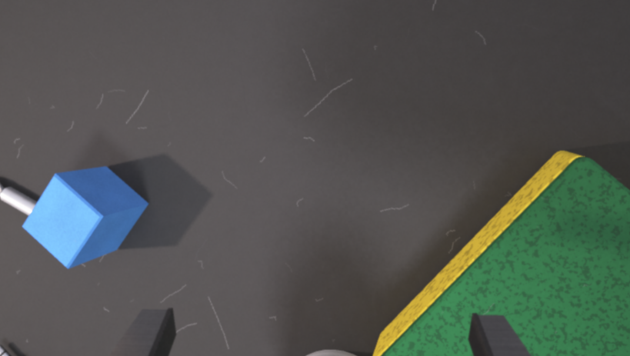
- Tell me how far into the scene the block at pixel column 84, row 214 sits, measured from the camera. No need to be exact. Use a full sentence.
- The camera sees the block at pixel column 84, row 214 at a depth of 21 centimeters.
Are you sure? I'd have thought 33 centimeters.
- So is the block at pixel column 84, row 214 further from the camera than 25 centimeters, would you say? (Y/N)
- N
